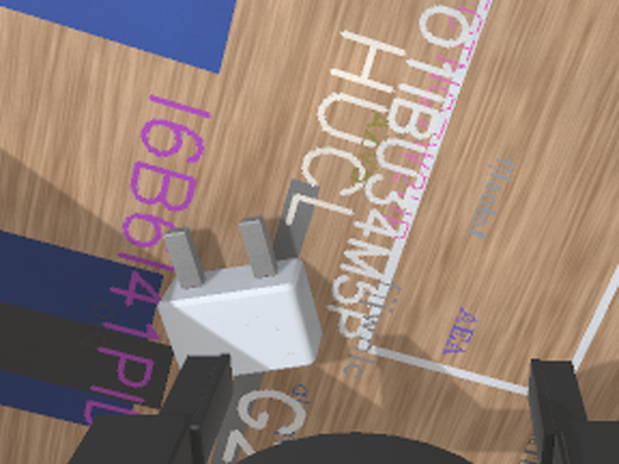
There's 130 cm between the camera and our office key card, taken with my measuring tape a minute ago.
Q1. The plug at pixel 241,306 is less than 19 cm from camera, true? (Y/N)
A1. N.

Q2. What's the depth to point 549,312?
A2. 24 cm.

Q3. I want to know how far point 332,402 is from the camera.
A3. 27 cm.

